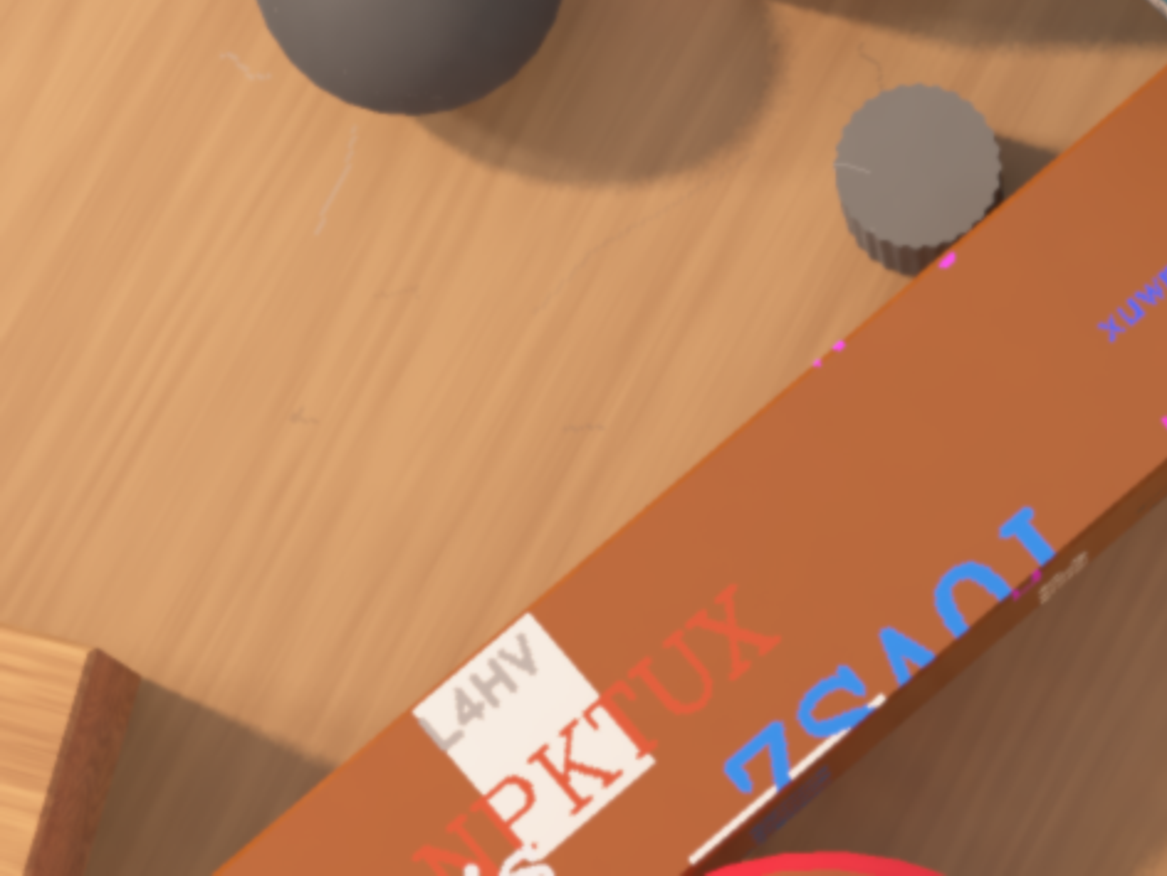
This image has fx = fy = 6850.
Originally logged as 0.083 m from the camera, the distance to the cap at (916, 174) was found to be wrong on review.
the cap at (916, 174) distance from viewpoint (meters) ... 0.916
